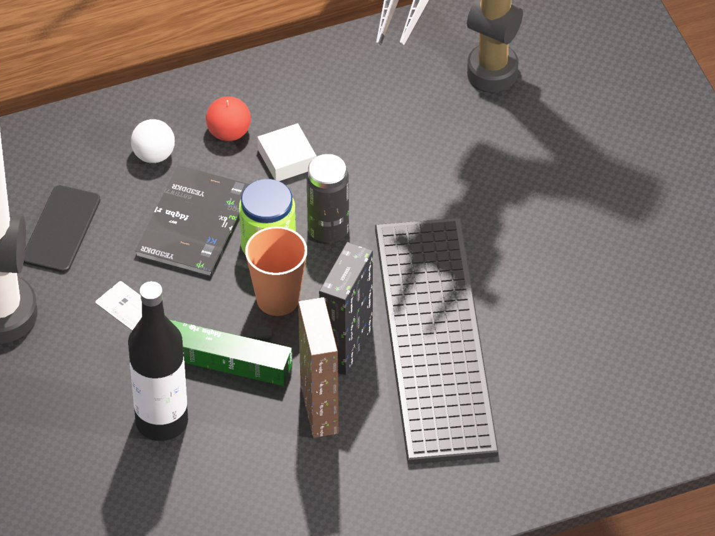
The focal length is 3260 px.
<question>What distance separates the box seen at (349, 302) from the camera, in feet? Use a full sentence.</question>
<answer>Along the camera's viewing axis, the box seen at (349, 302) is 15.2 ft out.</answer>
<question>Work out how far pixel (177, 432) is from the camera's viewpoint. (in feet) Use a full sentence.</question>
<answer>Measured from the camera, pixel (177, 432) is 15.3 ft away.</answer>
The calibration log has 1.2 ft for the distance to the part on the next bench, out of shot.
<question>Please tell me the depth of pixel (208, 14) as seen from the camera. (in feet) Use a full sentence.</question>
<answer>The depth of pixel (208, 14) is 17 ft.</answer>
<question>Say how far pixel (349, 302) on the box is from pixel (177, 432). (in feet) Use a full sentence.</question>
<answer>Measured in 3D, the distance from pixel (349, 302) on the box to pixel (177, 432) is 1 ft.</answer>
